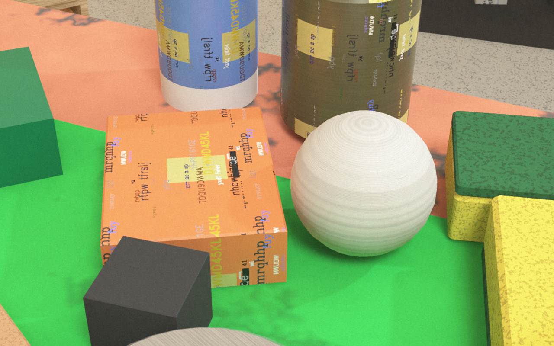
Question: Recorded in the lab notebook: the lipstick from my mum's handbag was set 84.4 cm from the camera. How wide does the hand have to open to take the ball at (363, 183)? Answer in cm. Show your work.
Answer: Distance ≈ 32.9 cm
Edges: (311, 235), (414, 132)
Size in the image = √((414 − 311)² + (235 − 132)²) = 146 px
Focal length ≈ 870 px
Physical size = distance × size in the image ÷ focal length = 32.9 × 146 ÷ 870 = 5.5 cm
